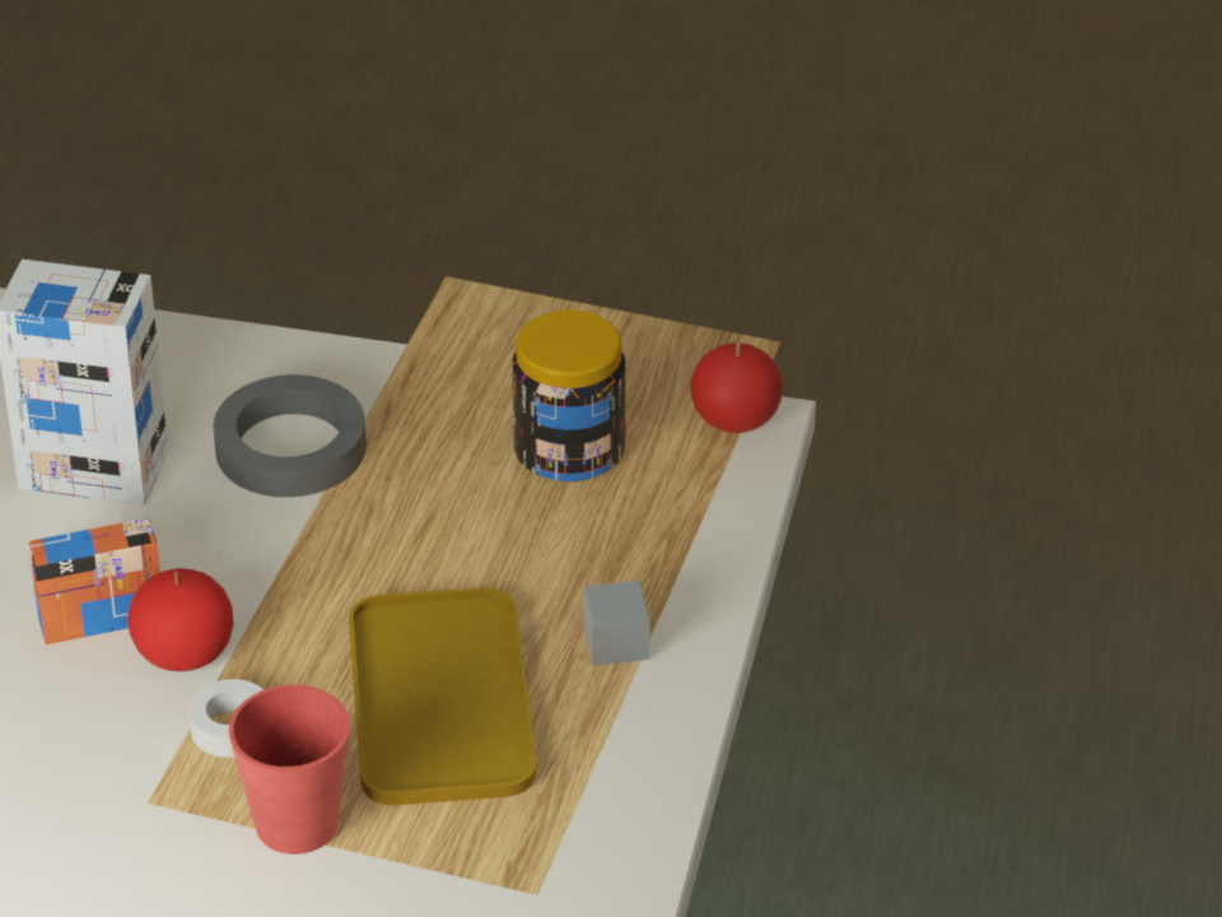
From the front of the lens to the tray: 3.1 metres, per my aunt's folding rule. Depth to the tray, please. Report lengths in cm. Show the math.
Depth = 310.0 cm (given)
So the depth is 310.0 cm.
